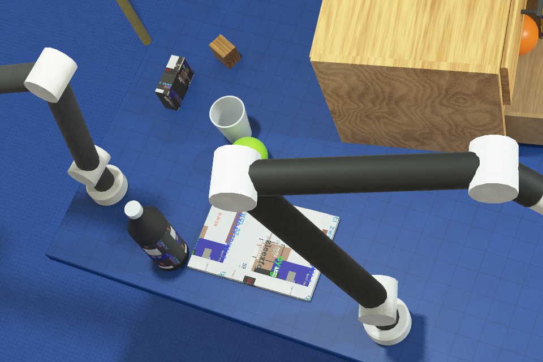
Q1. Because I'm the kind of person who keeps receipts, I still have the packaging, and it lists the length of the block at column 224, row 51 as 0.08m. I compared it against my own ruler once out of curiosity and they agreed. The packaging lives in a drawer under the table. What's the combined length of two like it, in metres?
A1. 0.16m.

